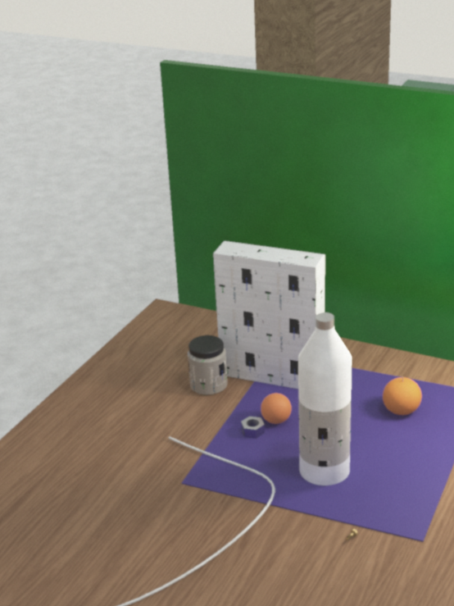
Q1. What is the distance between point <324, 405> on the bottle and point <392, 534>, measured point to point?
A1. My estimate is 0.24 meters.

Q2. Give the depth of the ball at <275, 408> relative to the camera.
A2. That's 1.97 meters.

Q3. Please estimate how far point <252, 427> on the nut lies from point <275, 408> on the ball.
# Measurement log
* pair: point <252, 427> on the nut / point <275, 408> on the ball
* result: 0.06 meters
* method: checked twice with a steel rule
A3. From what you told me, 0.06 meters.

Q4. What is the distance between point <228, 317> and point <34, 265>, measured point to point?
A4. I get 2.63 meters.

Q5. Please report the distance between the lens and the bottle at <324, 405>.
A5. Depth: 1.92 meters.

